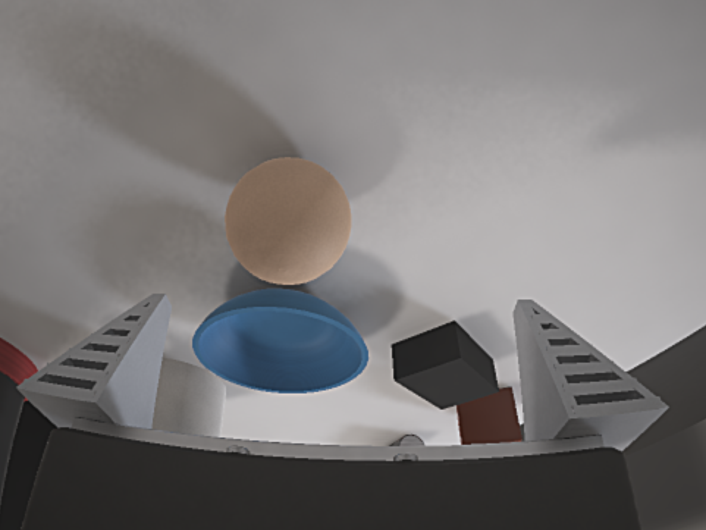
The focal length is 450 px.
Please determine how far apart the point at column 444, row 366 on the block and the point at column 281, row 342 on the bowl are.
8.3 centimetres

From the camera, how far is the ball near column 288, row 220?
12 centimetres

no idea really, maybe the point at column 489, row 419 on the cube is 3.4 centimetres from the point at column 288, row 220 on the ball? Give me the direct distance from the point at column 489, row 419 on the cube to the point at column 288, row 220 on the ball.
22.1 centimetres

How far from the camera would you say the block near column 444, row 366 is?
21.3 centimetres

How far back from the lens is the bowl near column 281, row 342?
22.7 centimetres

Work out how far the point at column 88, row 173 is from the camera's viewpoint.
14.6 centimetres

